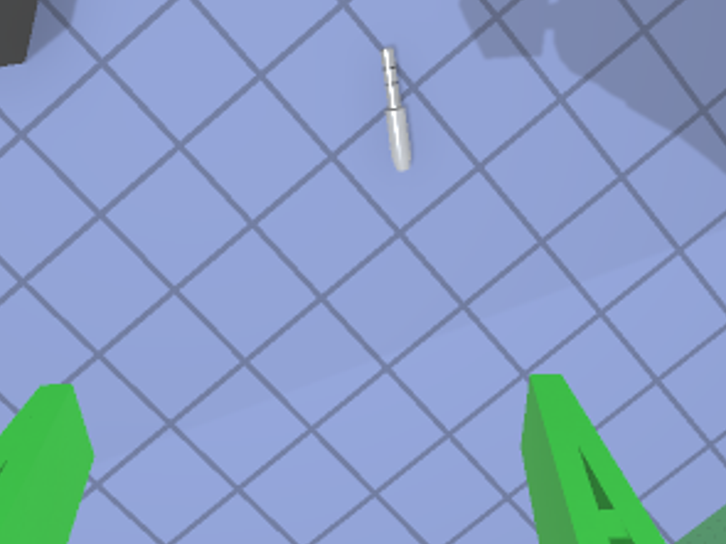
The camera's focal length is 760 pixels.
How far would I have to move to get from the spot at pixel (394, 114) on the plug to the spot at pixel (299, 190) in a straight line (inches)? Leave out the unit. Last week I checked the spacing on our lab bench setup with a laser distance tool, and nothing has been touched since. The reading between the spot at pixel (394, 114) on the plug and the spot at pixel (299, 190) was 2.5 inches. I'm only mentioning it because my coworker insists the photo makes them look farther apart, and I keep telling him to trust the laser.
2.5

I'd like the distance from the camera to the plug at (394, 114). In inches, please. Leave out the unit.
14.5

